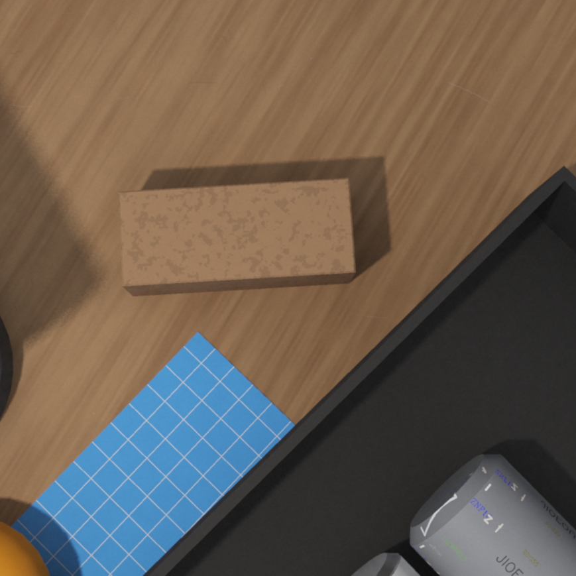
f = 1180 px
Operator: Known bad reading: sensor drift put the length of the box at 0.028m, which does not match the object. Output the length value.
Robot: 0.111m
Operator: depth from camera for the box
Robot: 0.568m
